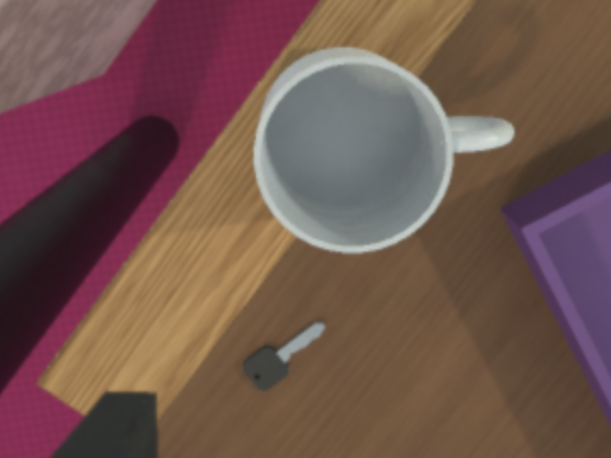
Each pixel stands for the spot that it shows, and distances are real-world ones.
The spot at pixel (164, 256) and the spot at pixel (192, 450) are 4.6 inches apart.
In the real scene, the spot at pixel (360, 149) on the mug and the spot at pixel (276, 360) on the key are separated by 5.1 inches, point to point.
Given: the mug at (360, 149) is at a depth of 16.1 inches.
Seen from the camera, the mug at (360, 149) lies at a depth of 16.1 inches.
